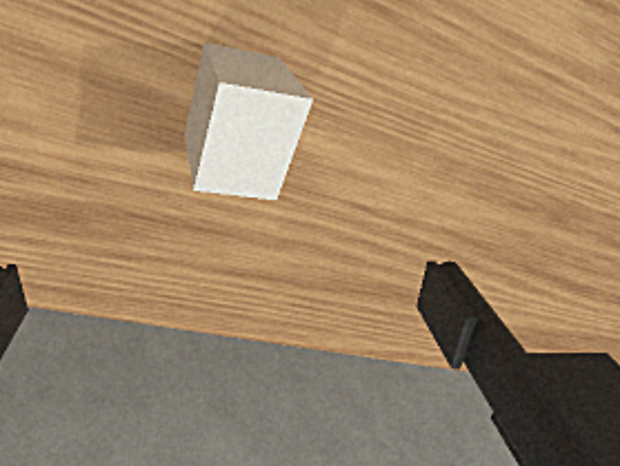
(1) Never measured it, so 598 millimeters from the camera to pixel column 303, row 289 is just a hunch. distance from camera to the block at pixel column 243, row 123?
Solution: Roughly 161 millimeters.
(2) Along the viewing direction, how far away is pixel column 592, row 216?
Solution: 344 millimeters.
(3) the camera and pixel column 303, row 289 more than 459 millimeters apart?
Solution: no
